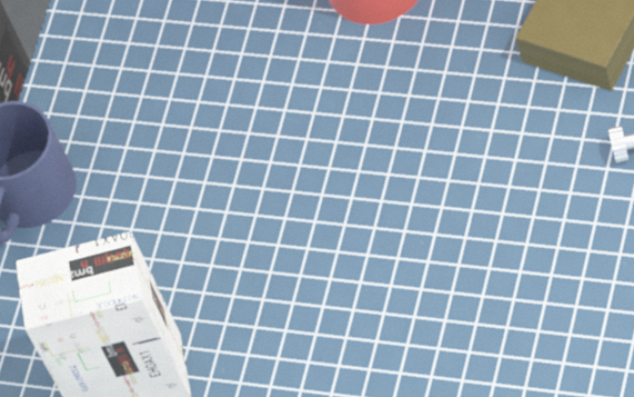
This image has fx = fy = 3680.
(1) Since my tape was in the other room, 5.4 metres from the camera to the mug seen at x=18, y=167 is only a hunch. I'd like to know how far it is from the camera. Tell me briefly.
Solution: Approximately 3.18 metres.
